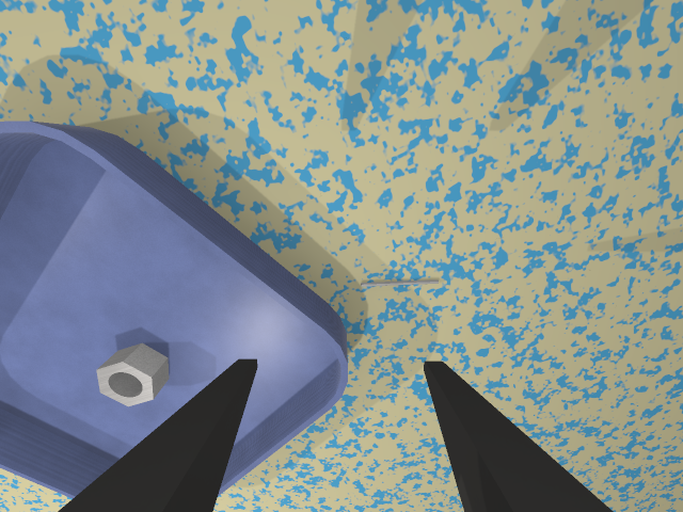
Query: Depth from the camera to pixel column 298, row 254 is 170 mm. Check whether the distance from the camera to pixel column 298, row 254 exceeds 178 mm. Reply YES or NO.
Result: NO
